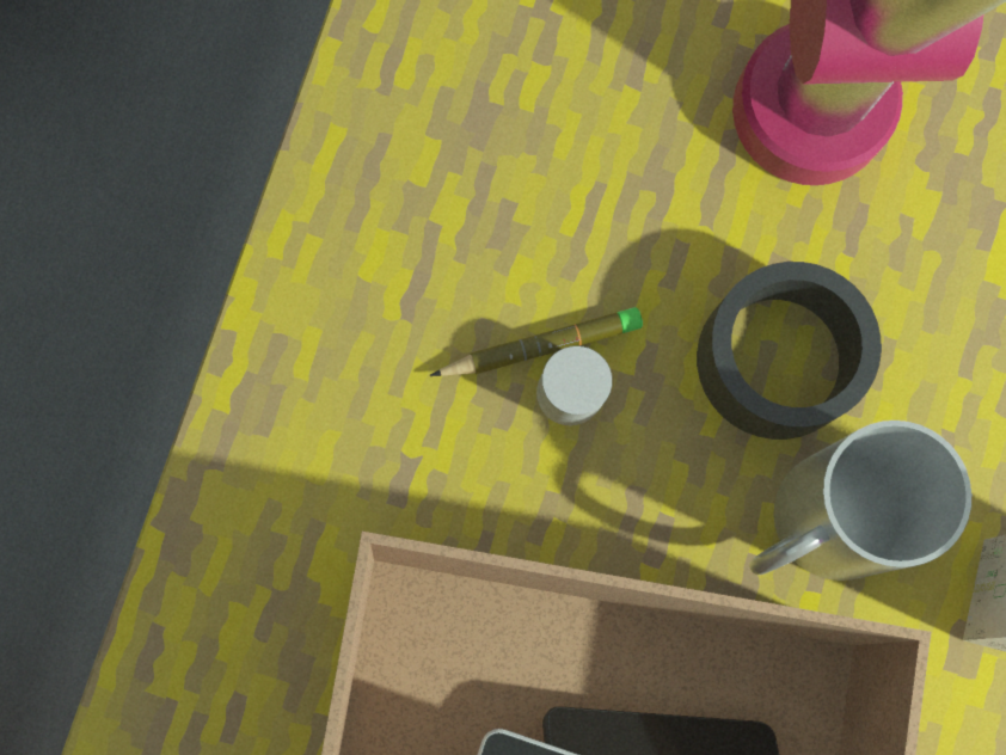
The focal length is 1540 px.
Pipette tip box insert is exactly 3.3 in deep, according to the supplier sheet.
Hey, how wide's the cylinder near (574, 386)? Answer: 1.6 in
